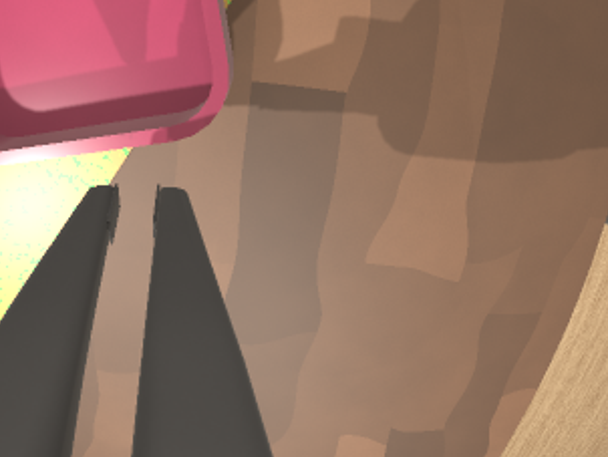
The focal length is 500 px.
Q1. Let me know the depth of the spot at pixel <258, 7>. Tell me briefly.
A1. 14.5 centimeters or so.

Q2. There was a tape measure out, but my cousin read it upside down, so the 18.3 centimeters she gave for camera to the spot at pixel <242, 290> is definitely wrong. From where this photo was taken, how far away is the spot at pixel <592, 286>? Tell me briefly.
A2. Close to 127.2 centimeters.

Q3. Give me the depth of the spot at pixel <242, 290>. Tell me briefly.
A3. Estimated at 18.6 centimeters.

